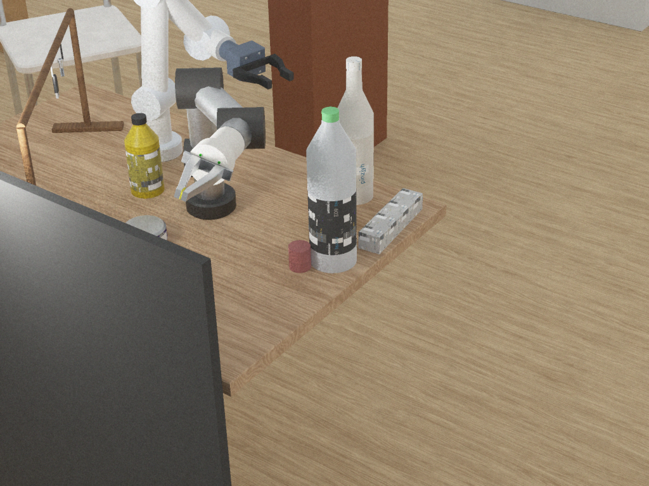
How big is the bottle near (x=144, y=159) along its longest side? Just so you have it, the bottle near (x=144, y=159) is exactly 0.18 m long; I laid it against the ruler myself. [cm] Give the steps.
True size = 18.0 cm (as stated)
So the length is 18.0 cm.
